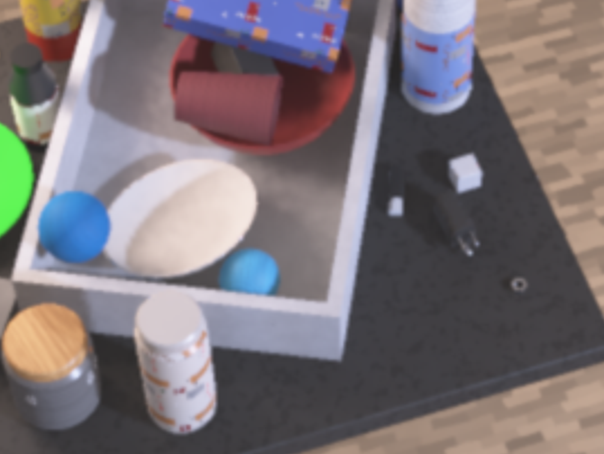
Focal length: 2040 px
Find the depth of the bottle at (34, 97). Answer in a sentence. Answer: The camera sees the bottle at (34, 97) at a depth of 1.96 metres.
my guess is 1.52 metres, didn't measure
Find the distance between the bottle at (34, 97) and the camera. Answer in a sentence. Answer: The distance between the lens and the bottle at (34, 97) is 1.96 metres.
